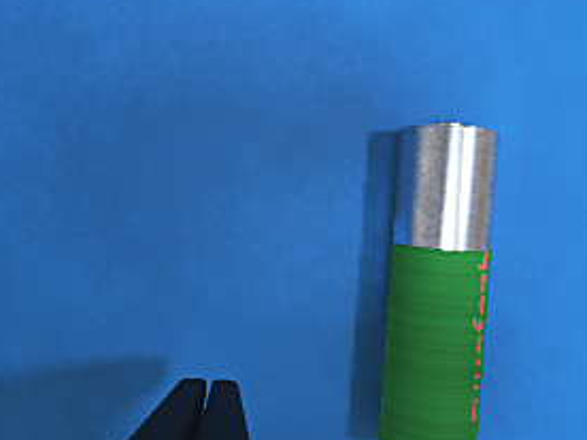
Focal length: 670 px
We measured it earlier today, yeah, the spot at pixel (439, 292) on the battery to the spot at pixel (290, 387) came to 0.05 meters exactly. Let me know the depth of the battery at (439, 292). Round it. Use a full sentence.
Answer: The distance between the lens and the battery at (439, 292) is 0.17 meters.
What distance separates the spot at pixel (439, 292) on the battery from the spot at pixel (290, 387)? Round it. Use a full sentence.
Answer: In the real scene, the spot at pixel (439, 292) on the battery and the spot at pixel (290, 387) are separated by 0.05 meters, point to point.
